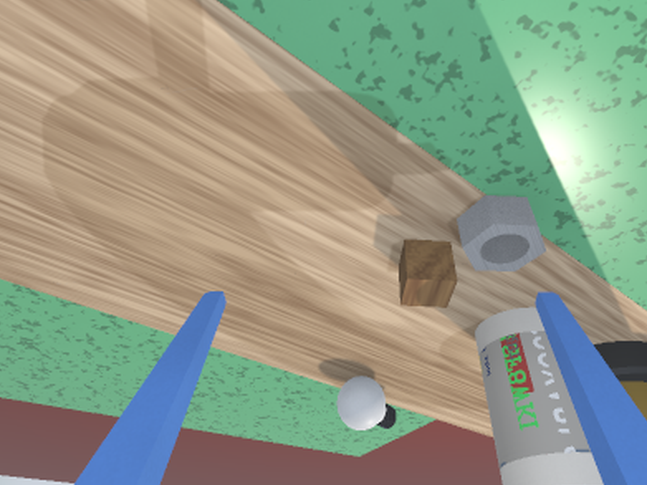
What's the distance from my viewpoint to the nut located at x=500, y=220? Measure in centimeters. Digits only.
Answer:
16
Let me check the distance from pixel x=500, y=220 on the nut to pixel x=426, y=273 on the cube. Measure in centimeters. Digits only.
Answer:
4
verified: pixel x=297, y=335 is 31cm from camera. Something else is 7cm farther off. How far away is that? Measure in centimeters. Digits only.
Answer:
38
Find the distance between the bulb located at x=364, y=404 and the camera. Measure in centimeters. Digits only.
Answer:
33
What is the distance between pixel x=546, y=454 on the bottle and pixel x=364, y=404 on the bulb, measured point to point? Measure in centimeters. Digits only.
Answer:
14
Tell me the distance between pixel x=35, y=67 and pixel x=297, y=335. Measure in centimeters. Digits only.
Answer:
22
